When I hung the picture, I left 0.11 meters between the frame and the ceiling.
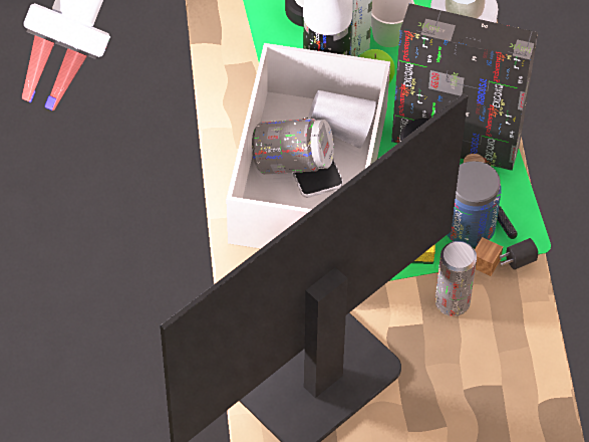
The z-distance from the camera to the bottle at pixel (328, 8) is 3.21 meters.
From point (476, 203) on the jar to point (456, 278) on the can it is 0.13 meters.
